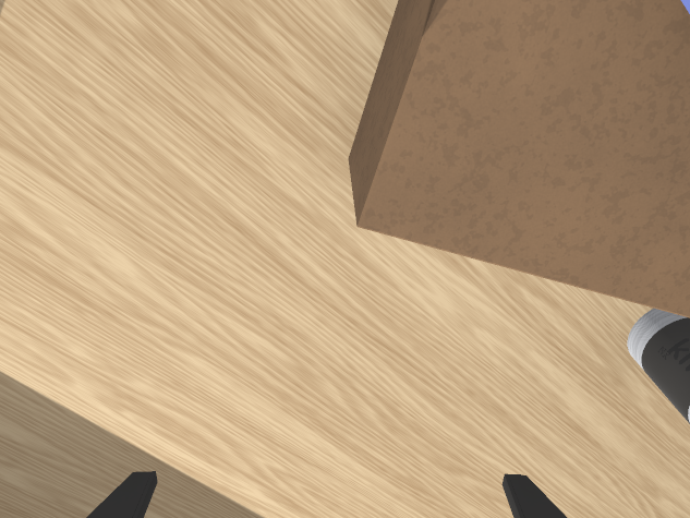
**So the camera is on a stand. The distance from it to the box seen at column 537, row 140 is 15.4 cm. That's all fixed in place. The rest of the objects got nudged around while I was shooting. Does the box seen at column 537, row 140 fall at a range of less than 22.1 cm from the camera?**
yes

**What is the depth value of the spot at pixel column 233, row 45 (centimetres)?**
21.6 cm

